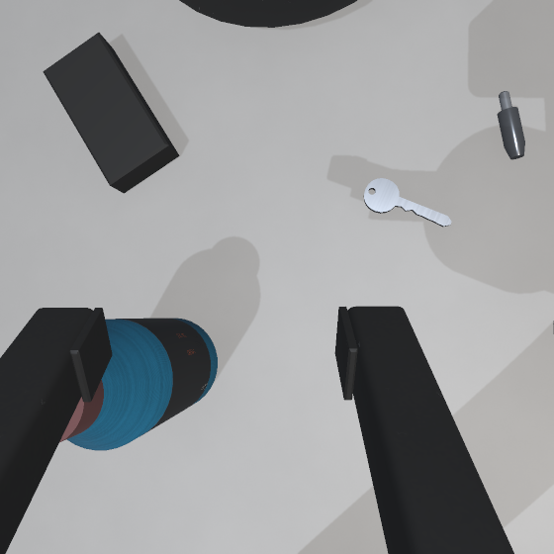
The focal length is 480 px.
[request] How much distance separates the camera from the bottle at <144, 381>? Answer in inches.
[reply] Somewhere near 7.3 in.
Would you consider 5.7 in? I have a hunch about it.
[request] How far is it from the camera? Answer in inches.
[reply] About 7.3 in from the camera.
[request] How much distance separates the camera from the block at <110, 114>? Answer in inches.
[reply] It's 10.9 in away.
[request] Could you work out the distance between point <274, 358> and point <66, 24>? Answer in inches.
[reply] It's about 10 in.
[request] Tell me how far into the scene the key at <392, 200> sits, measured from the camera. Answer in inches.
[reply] 10.5 in from the camera.
